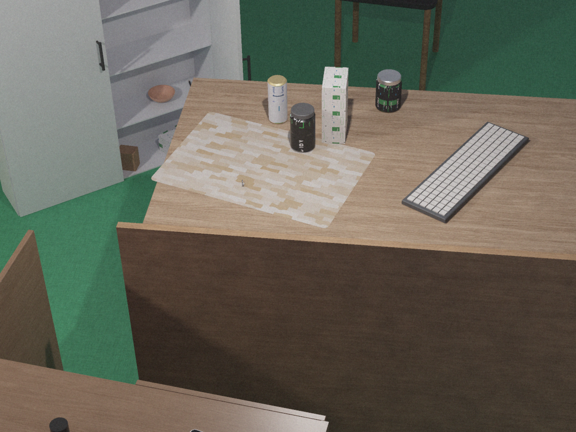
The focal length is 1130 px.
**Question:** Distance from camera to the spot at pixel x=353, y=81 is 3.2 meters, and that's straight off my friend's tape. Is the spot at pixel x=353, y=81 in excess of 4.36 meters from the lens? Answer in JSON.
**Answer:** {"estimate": false}

